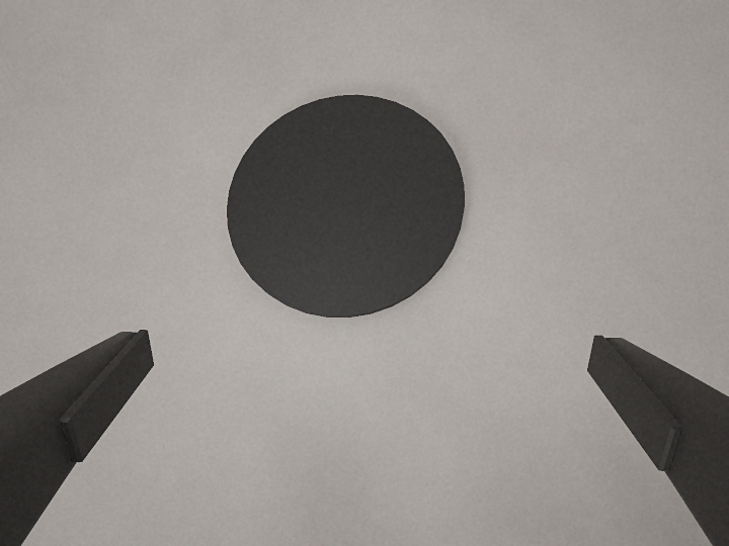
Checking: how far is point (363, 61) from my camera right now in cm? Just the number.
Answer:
23.9
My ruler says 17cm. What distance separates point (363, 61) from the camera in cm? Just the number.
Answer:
17
